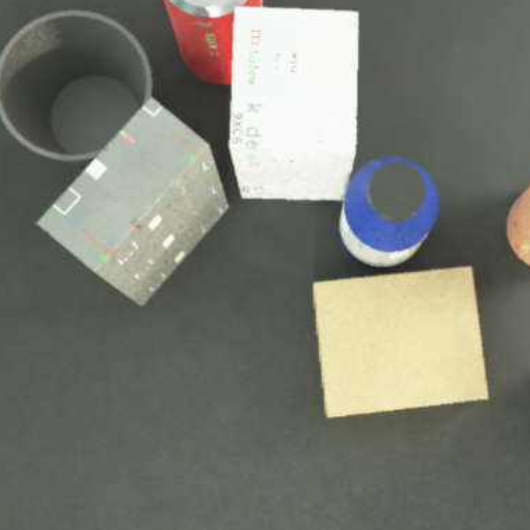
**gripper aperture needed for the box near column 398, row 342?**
0.095 m.

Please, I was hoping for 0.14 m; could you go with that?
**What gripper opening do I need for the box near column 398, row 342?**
0.095 m.

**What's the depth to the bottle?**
0.613 m.

